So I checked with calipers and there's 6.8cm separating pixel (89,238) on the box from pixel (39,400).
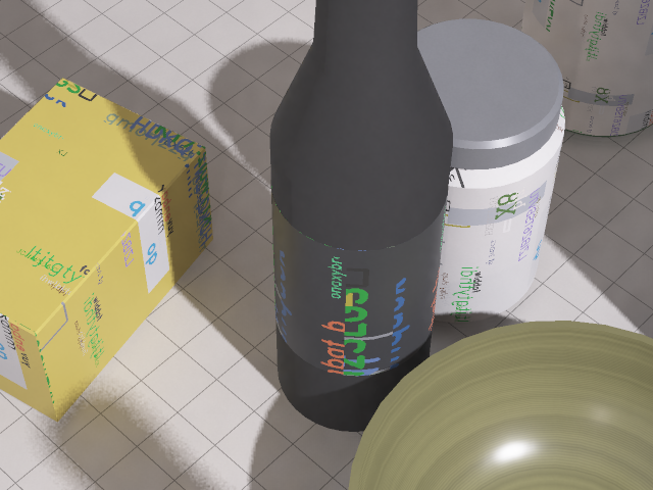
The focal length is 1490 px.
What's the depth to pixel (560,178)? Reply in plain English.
The range from the camera to pixel (560,178) is 66.2cm.

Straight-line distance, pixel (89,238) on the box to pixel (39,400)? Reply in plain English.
Going straight from pixel (89,238) on the box to pixel (39,400) covers 6.8cm.

